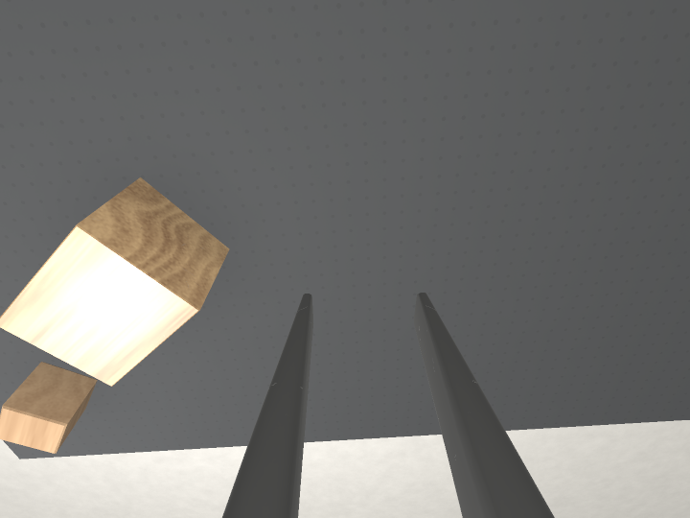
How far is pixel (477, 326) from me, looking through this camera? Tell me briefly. The camera is separated from pixel (477, 326) by 22.8 centimeters.
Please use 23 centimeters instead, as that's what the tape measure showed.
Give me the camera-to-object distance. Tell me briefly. In camera coordinates, pixel (477, 326) has a depth of 23 centimeters.
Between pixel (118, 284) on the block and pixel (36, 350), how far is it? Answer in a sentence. A string stretched from pixel (118, 284) on the block to pixel (36, 350) would measure 14.3 centimeters.
